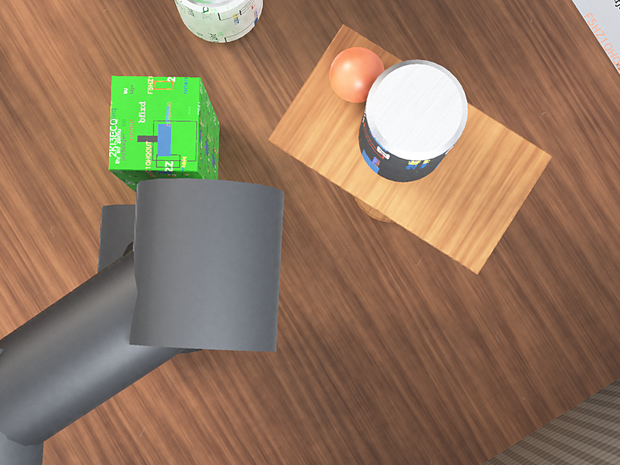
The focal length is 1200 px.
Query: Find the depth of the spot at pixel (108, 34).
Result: Approx. 1.115 m.
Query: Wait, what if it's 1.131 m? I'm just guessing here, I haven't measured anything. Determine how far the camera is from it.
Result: Approx. 1.115 m.
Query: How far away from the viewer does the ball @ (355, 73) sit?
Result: Approx. 0.861 m.
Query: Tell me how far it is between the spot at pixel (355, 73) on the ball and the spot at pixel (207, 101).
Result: Approx. 0.165 m.
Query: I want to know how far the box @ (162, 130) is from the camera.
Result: Approx. 0.907 m.
